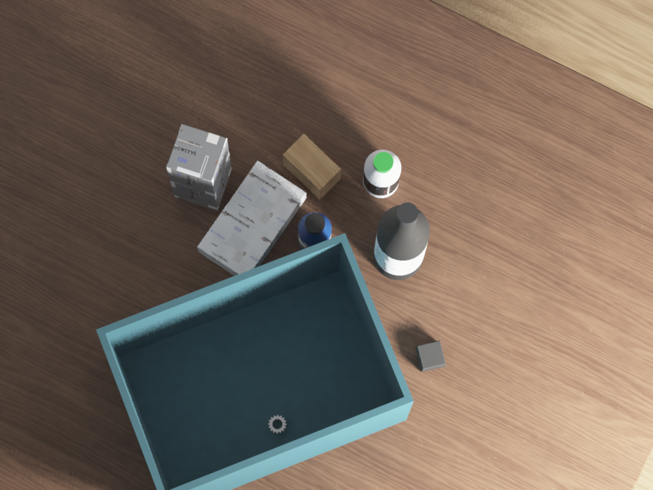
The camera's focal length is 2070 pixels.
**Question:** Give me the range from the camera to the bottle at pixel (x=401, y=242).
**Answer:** Roughly 2.97 m.

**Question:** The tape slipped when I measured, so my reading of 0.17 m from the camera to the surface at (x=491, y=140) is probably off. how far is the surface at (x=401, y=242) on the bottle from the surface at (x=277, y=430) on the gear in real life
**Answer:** Roughly 0.36 m.

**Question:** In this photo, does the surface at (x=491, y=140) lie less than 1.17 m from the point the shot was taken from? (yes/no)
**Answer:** No.

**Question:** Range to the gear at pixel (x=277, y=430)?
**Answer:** Roughly 3.11 m.

